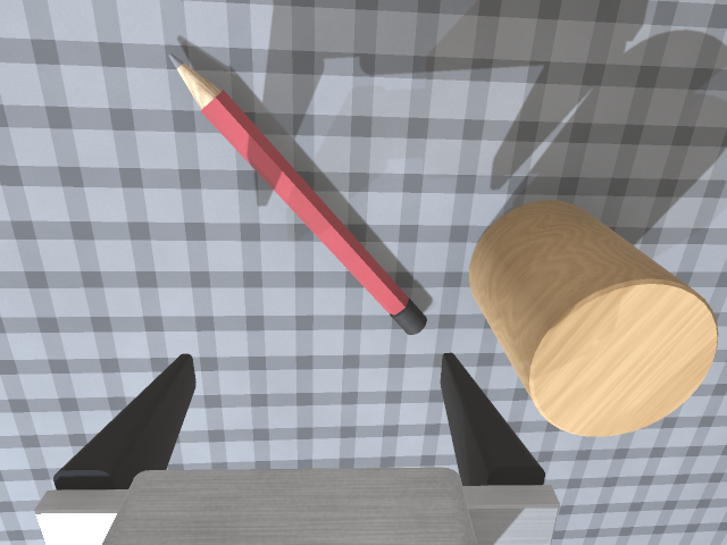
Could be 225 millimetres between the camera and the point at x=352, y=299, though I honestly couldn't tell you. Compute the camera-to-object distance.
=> 217 millimetres
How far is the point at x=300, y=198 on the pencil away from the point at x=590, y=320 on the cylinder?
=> 102 millimetres
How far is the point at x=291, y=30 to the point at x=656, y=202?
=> 154 millimetres
